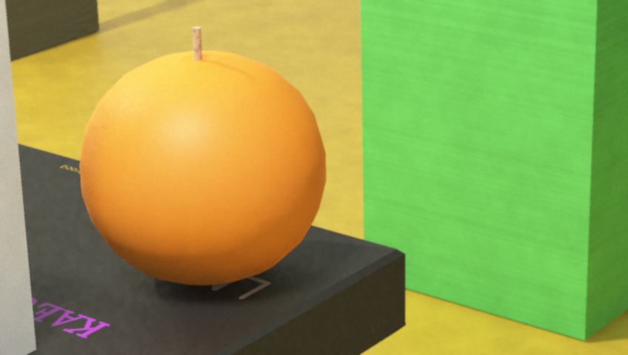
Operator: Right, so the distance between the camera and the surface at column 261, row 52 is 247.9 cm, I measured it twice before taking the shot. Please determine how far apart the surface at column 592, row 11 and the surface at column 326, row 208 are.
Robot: 51.6 cm.
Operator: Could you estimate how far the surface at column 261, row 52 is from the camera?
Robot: 247.9 cm.
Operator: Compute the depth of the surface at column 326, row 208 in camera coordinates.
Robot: 193.8 cm.
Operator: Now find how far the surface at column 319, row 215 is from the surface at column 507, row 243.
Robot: 33 cm.
